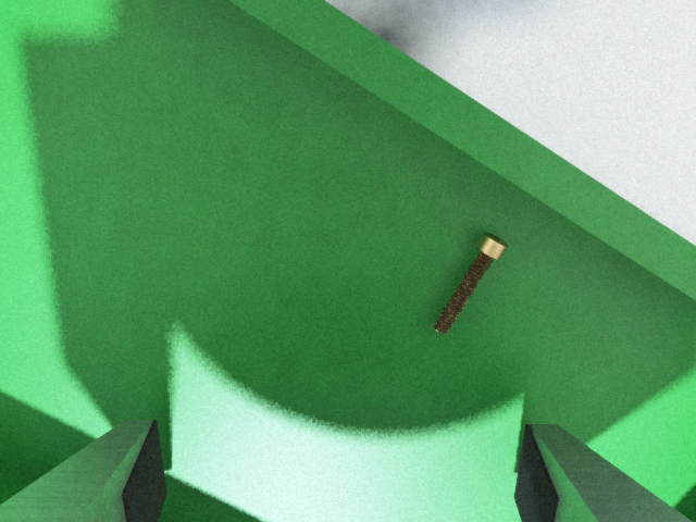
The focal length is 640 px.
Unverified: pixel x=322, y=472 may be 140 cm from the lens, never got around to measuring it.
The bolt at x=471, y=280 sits 10.9 cm from the camera.
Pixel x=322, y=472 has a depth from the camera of 12.5 cm.
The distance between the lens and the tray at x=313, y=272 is 11.2 cm.
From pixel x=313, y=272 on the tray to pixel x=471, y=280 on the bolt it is 2.7 cm.
